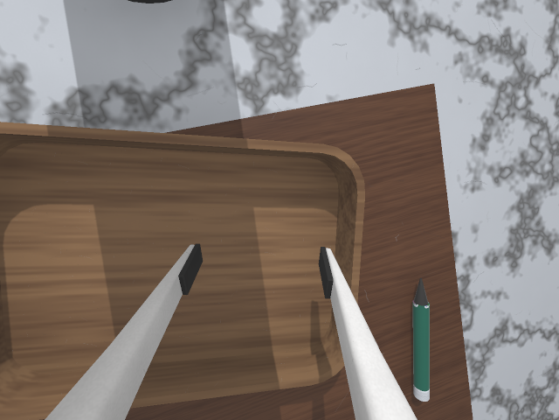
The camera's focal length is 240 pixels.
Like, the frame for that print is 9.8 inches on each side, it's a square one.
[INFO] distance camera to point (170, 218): 5.6 inches
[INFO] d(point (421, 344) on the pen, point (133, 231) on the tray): 8.3 inches
